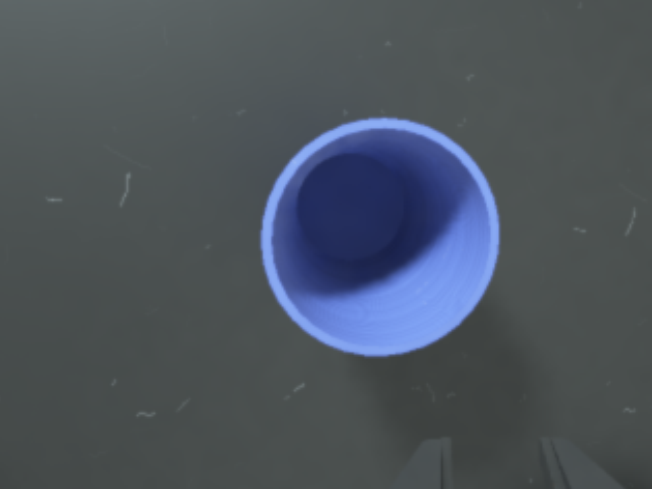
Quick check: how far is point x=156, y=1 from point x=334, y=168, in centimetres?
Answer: 10.2 centimetres or so.
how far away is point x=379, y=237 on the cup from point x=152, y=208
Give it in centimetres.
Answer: Just about 10 centimetres.
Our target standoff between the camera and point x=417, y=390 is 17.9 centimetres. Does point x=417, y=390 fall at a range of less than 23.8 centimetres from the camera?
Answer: nope
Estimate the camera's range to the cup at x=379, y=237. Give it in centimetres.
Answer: It's 34.3 centimetres away.
